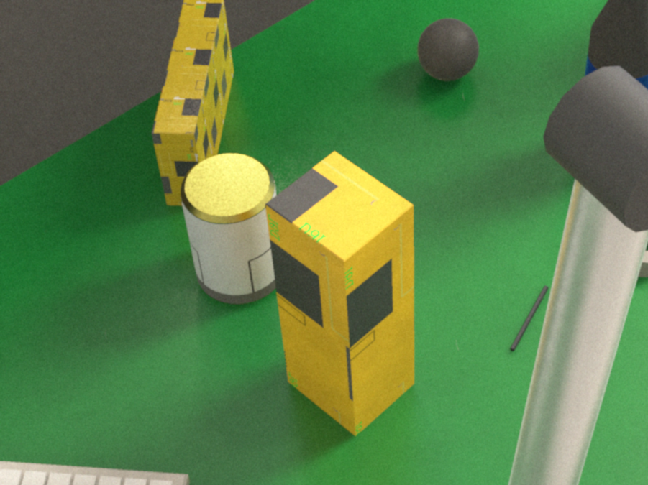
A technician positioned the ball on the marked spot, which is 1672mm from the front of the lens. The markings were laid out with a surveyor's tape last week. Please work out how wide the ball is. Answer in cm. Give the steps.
Depth = 167.2 cm (as stated)
Edge pixels: (417, 49), (478, 49)
Size in the image = 478 - 417 = 61 px
Focal length ≈ 1380 px
True size = depth × size in the image / focal length = 167.2 × 61 / 1380 = 7.4 cm
